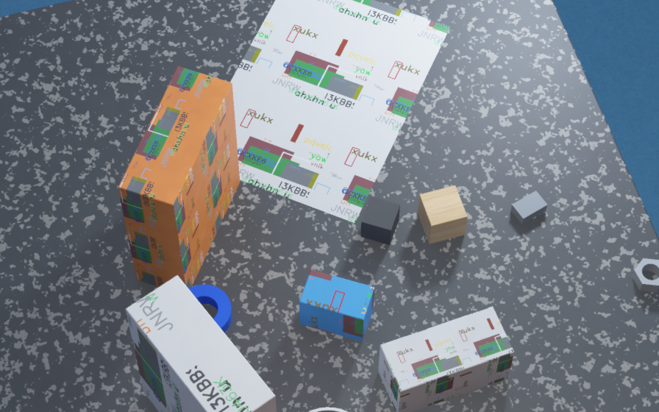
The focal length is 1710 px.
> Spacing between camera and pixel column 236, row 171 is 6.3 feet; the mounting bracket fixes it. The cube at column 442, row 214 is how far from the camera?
about 6.2 feet
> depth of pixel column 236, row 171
6.3 feet
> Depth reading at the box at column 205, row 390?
about 5.3 feet
